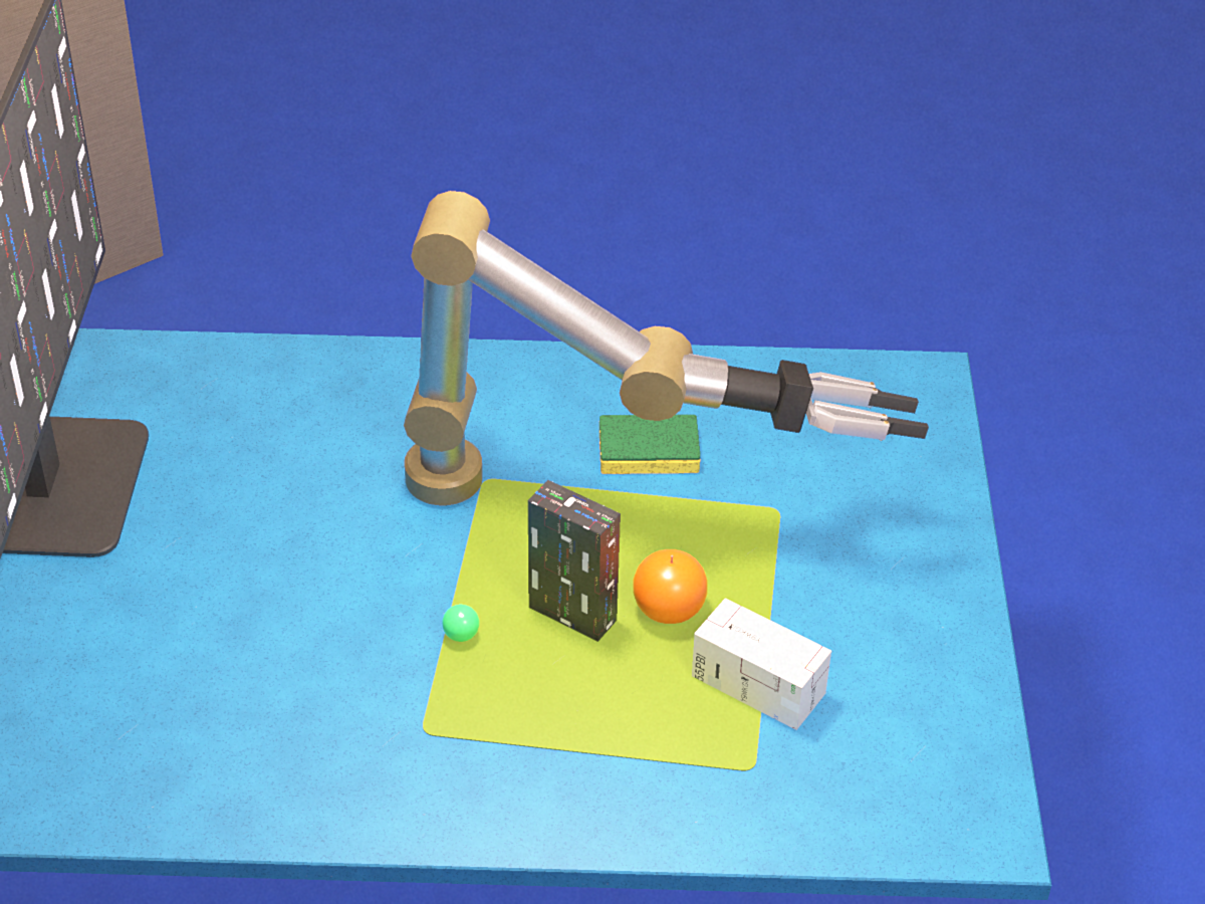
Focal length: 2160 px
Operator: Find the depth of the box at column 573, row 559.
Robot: 2.25 meters
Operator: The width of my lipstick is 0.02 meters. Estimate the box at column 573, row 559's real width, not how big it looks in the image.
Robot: 0.1 meters
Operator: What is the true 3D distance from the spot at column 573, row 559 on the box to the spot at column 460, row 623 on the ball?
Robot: 0.14 meters
